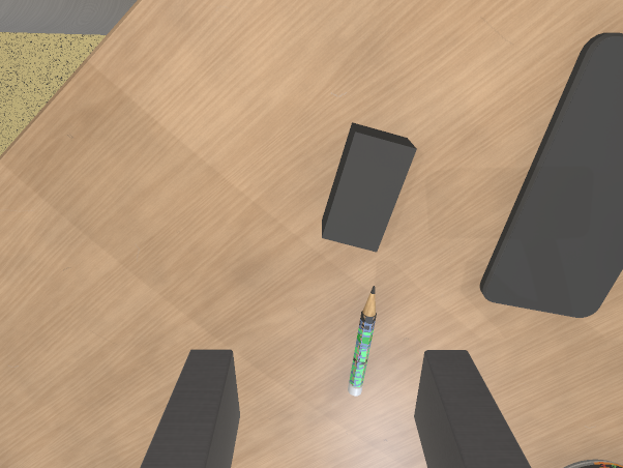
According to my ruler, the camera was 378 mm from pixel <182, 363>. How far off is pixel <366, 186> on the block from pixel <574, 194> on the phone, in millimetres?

Straight line: 148 mm.

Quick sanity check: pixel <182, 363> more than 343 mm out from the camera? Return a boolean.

true

